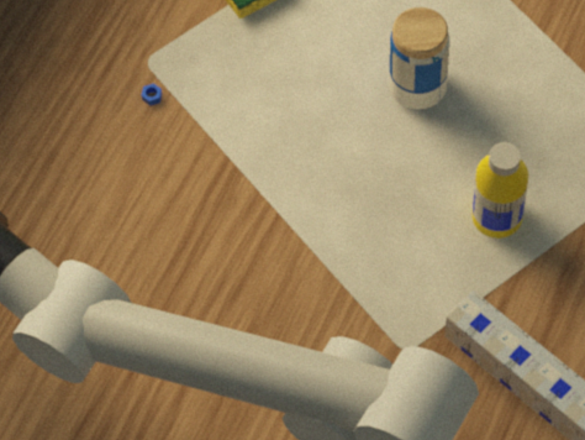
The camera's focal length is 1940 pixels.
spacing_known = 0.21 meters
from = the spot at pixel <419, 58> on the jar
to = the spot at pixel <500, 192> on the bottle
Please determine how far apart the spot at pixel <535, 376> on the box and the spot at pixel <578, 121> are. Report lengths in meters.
0.4 meters
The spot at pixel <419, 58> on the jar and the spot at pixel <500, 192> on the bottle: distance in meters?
0.21 meters
